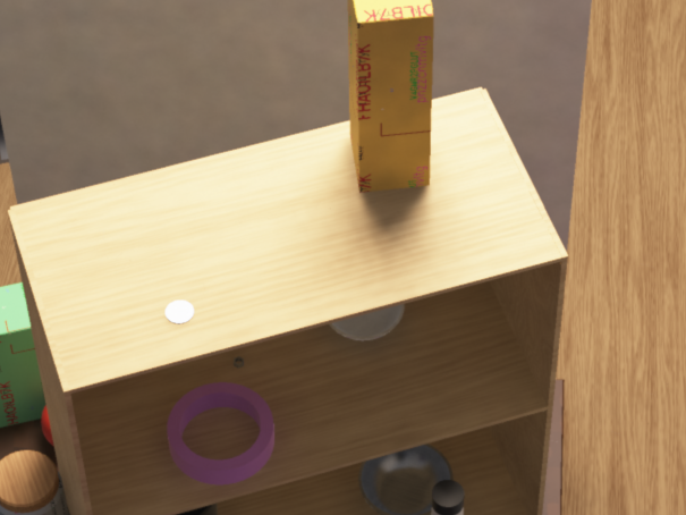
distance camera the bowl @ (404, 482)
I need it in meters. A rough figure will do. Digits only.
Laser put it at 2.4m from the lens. 2.4
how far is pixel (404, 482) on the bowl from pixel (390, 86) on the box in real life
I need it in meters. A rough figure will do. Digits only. 0.6
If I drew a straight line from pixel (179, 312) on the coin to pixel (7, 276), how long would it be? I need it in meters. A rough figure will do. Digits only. 1.5
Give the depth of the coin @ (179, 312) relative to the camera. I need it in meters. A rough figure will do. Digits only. 2
